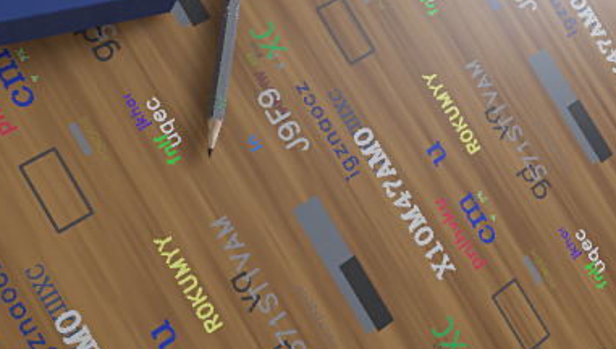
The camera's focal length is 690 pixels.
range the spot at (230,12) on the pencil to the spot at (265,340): 152mm
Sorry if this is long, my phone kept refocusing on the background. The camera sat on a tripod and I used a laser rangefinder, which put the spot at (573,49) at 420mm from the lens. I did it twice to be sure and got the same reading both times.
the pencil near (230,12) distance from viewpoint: 323mm
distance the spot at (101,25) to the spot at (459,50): 191mm
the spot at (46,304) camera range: 268mm
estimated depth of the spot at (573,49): 420mm
